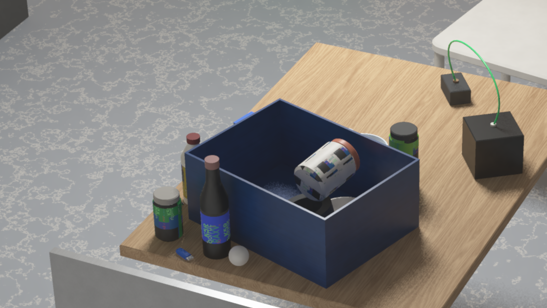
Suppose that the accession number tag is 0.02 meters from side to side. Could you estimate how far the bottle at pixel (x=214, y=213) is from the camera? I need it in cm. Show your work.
Physical size ≈ 5.8 cm
Edge pixels: (200, 208), (228, 206)
Apparent size = √((228 - 200)² + (208 - 206)²) = 28 px
Focal length ≈ 1900 px
Distance from the camera = focal length · physical size / apparent size = 1900 · 5.8 / 28 = 393.6 cm
